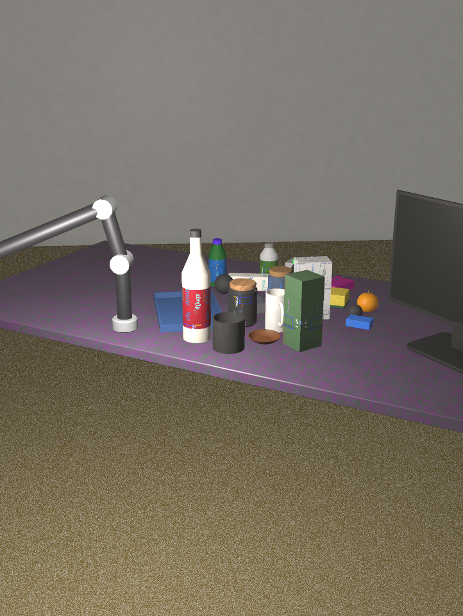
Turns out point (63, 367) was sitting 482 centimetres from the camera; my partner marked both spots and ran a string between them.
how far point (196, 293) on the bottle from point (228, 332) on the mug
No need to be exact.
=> 19 centimetres
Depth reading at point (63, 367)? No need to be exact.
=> 482 centimetres
